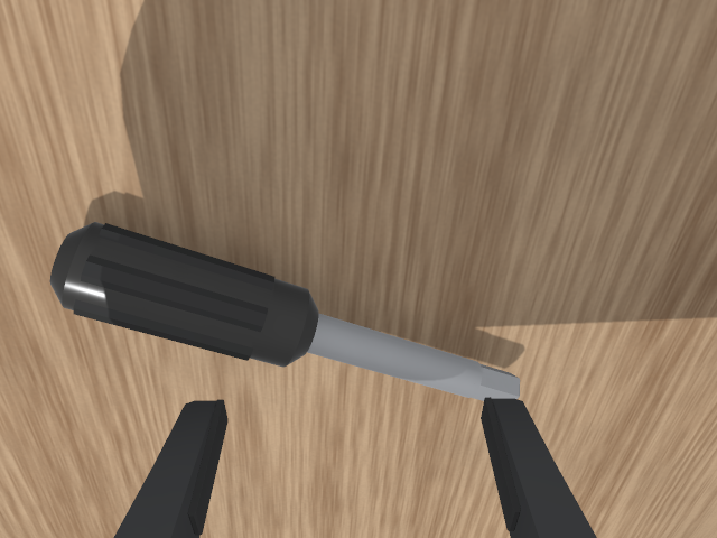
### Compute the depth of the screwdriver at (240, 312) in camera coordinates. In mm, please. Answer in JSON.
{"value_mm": 93}

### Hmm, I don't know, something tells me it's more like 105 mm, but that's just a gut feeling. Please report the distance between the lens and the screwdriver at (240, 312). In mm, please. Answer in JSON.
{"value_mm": 93}

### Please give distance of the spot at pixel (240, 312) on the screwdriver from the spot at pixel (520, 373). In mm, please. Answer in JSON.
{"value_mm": 69}

